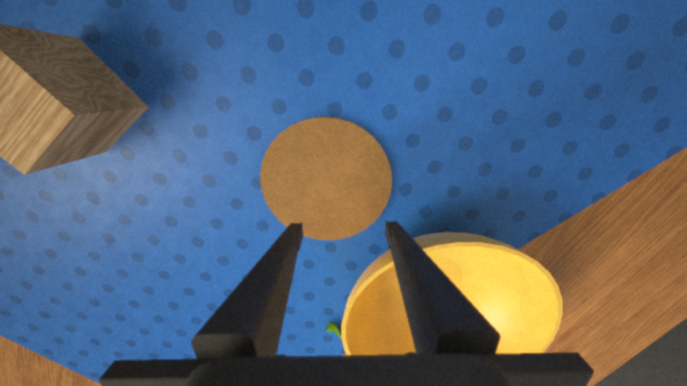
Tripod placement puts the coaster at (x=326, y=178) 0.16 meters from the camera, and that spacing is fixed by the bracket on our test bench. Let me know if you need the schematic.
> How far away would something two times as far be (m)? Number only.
0.32
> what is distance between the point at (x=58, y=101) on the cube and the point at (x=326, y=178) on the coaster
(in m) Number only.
0.12
